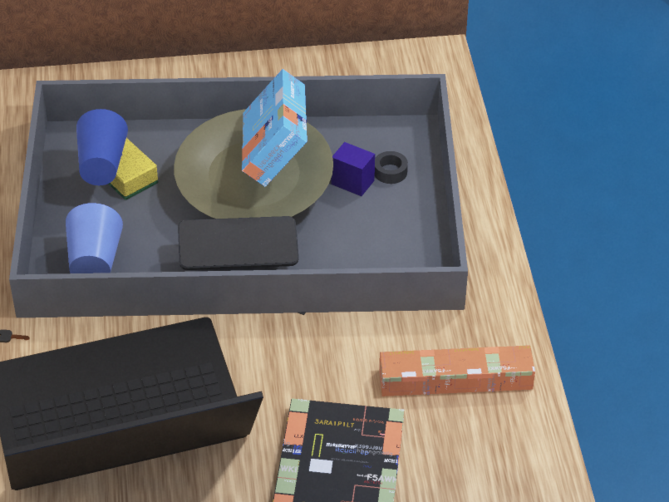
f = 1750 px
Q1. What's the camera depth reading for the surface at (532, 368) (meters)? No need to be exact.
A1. 2.2

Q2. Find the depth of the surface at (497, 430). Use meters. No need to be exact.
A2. 2.2

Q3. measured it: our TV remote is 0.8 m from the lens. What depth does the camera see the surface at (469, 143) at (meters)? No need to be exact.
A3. 2.6

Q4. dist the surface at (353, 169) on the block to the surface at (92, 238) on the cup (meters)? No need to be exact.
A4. 0.4

